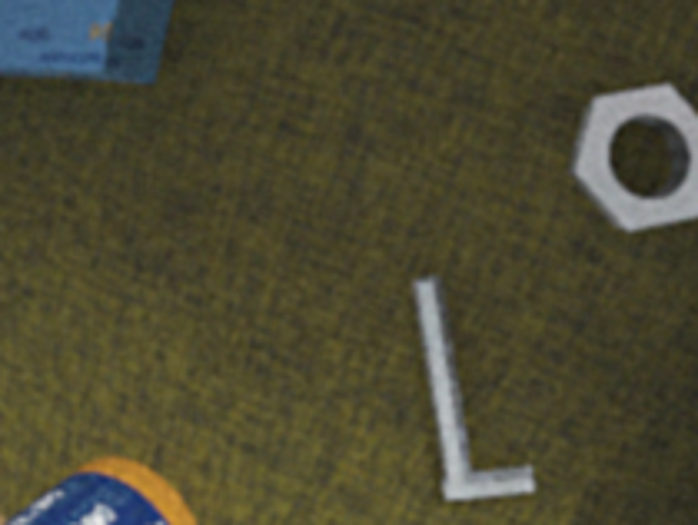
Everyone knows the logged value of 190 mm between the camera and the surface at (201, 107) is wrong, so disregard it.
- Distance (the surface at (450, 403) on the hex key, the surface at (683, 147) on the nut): 108 mm.
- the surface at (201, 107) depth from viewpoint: 210 mm.
